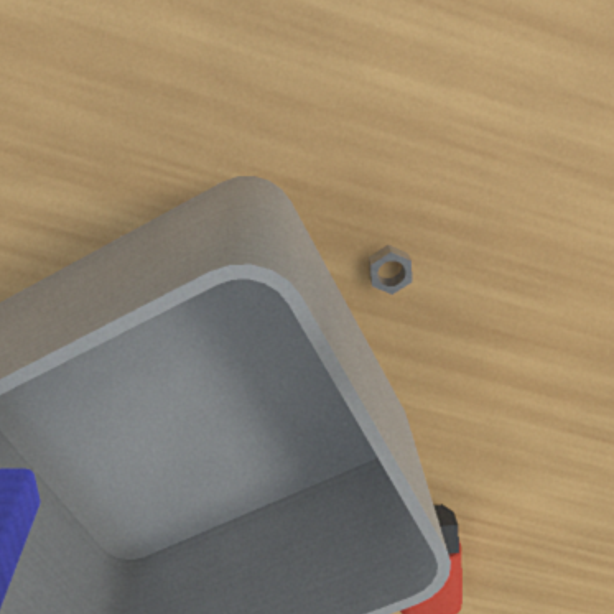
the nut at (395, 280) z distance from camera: 25 centimetres
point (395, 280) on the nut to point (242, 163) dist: 6 centimetres
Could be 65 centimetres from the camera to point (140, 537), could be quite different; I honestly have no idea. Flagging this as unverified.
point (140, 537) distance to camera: 29 centimetres
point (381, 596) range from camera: 22 centimetres
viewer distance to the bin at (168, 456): 27 centimetres
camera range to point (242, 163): 23 centimetres
